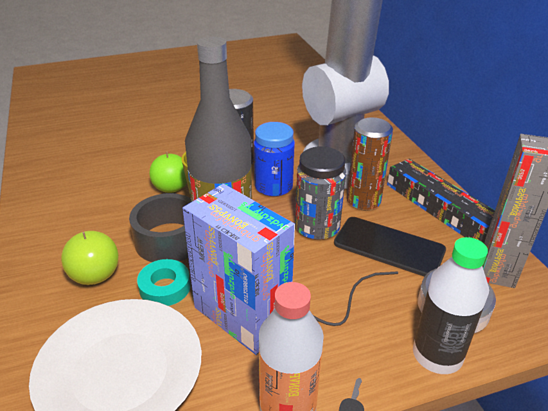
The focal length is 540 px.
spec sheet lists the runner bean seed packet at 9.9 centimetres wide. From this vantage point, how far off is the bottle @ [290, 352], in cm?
Around 45.5 cm.
